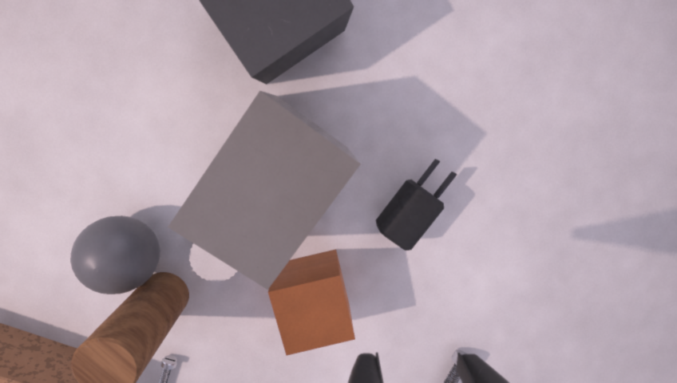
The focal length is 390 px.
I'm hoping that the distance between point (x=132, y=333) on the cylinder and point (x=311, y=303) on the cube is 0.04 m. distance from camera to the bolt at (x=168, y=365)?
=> 0.243 m
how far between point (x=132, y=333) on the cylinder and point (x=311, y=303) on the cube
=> 0.086 m
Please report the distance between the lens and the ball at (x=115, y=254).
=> 0.195 m
